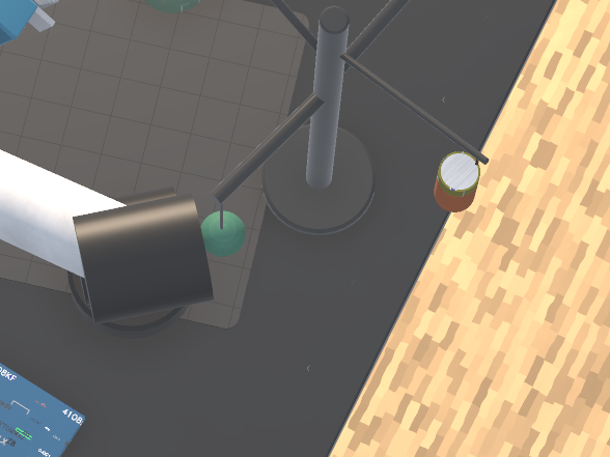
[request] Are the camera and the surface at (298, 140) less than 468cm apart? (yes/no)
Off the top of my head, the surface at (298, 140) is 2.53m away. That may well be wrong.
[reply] Yes.
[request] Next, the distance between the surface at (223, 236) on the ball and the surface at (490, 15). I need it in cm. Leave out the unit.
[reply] 40
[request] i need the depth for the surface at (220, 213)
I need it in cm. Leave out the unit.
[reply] 290
